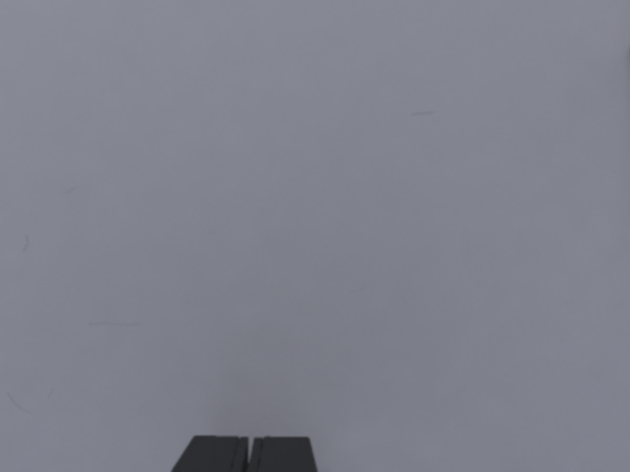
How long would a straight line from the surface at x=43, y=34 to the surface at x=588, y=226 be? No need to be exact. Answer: 11 centimeters.
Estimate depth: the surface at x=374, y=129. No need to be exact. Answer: 12 centimeters.
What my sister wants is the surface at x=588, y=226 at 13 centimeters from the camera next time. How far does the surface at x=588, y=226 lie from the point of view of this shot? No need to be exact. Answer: 12 centimeters.
